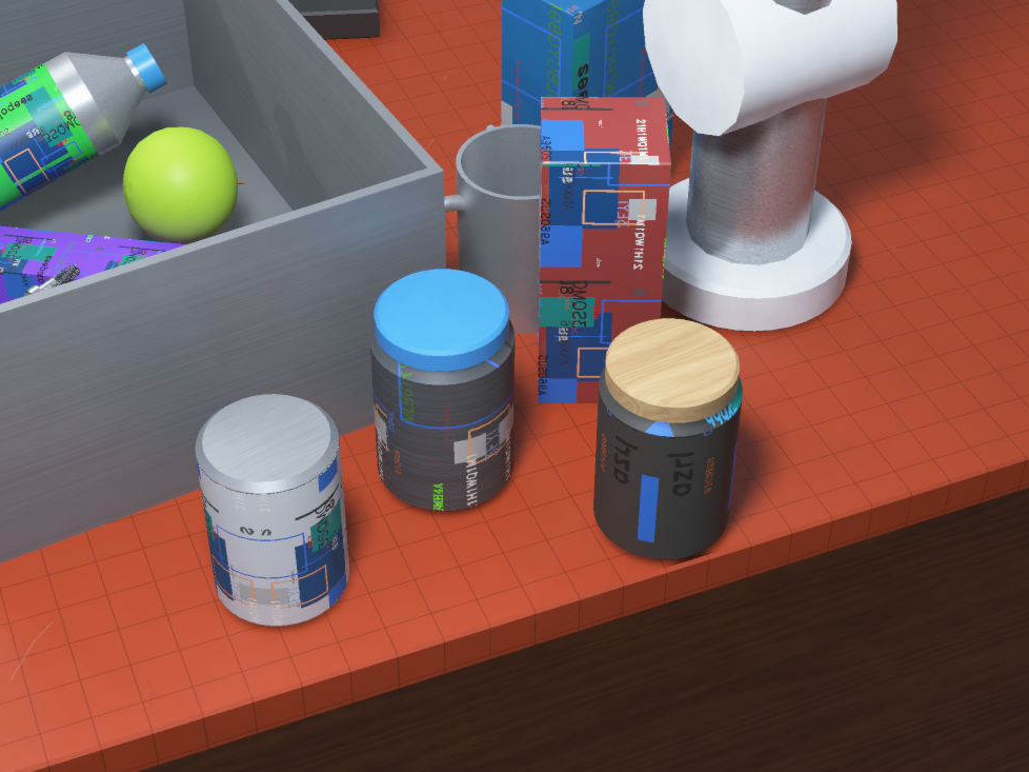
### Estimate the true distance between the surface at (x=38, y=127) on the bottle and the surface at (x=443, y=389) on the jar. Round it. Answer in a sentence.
As the crow flies, the surface at (x=38, y=127) on the bottle to the surface at (x=443, y=389) on the jar is 36 centimeters.

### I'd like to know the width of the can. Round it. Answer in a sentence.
The physical width of the can comes out to 7 centimeters.

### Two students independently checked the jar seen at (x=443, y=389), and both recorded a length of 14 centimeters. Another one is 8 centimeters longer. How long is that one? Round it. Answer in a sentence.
It works out to 22 centimeters.

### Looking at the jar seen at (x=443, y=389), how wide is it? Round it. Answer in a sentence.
For the jar seen at (x=443, y=389), the width is 8 centimeters.

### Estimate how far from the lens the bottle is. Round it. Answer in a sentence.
Along the camera's viewing axis, the bottle is 121 centimeters out.

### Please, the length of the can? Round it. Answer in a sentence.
The true length of the can, not its pixel size, is 13 centimeters.

